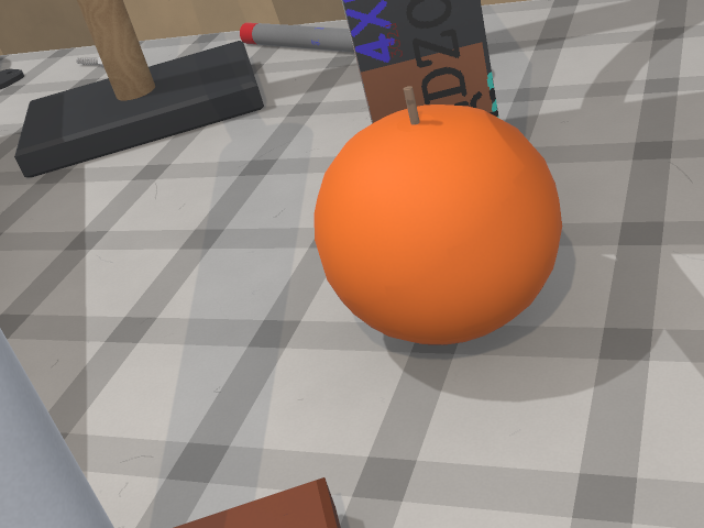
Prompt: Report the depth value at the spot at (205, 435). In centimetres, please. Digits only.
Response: 26.1

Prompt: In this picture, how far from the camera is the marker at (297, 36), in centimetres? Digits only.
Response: 50.1

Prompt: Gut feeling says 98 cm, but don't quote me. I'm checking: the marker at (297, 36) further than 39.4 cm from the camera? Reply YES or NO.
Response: YES

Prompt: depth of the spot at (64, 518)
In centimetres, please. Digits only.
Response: 14.4

